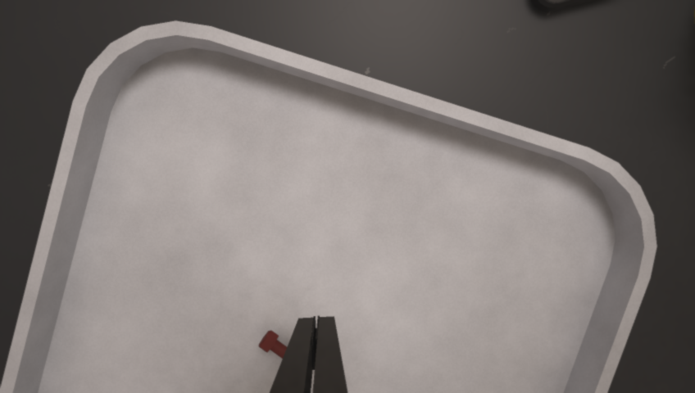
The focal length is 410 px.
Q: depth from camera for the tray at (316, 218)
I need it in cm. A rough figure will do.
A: About 20 centimetres
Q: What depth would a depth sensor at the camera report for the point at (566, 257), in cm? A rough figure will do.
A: About 21 centimetres
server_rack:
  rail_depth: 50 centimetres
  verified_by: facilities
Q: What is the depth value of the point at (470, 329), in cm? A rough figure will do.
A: About 21 centimetres
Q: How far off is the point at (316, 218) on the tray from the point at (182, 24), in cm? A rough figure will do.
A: About 11 centimetres
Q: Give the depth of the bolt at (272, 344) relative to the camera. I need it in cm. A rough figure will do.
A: About 20 centimetres
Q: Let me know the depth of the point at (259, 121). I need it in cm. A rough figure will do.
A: About 20 centimetres
